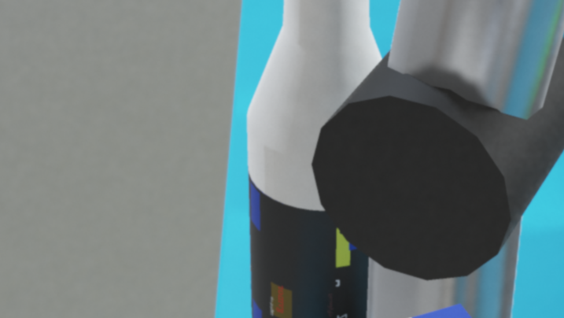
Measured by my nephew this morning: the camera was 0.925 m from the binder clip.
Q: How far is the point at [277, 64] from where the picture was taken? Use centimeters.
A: Approx. 58.4 cm
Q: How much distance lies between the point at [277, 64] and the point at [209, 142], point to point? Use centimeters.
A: Approx. 187.4 cm
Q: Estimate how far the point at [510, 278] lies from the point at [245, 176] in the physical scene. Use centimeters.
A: Approx. 30.5 cm
